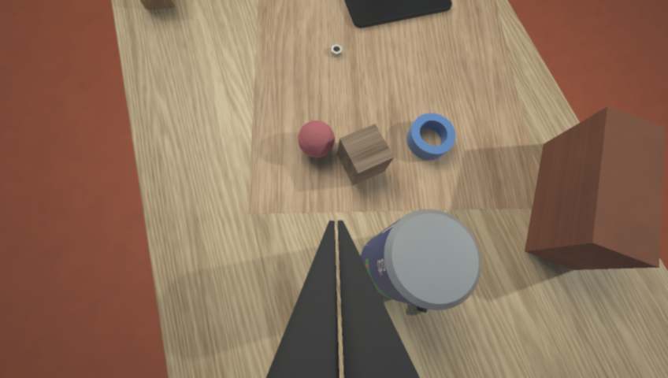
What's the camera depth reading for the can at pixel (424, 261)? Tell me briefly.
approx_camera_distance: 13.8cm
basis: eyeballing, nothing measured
19.6cm.
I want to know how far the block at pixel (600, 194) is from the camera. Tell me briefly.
Somewhere near 26cm.
